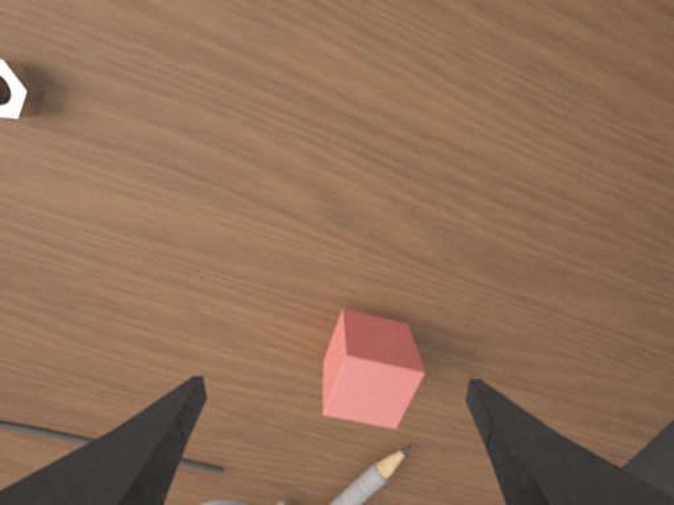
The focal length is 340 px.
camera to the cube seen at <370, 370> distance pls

0.203 m

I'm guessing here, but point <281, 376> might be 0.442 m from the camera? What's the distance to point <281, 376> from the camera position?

0.267 m

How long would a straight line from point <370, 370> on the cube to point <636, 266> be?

0.199 m

